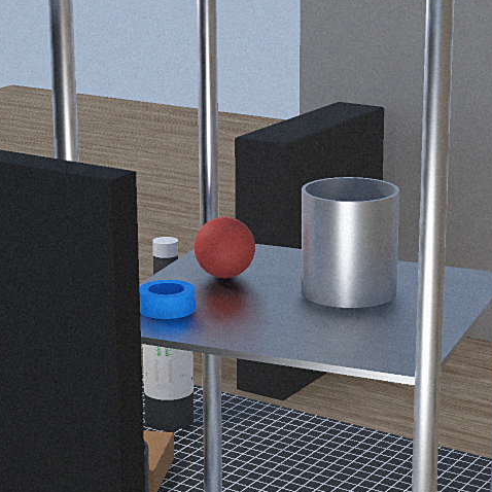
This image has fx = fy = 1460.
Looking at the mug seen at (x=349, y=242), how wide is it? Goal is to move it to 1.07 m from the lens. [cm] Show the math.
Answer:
Distance ≈ 127.3 cm
Endpoints: (302, 242), (397, 242)
Span in the image = 397 - 302 = 95 px
True span = distance * span in the image / focal length = 127.3 * 95 / 1460 = 8.3 cm
